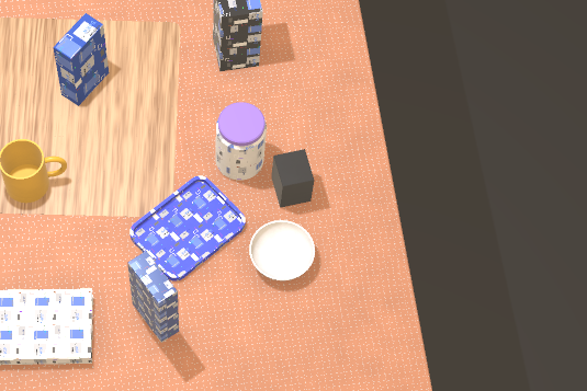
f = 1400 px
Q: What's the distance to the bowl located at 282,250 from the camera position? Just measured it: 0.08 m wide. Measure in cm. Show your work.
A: Physical size = 8.0 cm (from the question)
Edges: (249, 250), (314, 250)
Size in the image = 314 − 249 = 65 px
Distance = focal length × physical size / size in the image = 1400 × 8.0 / 65 = 172.3 cm
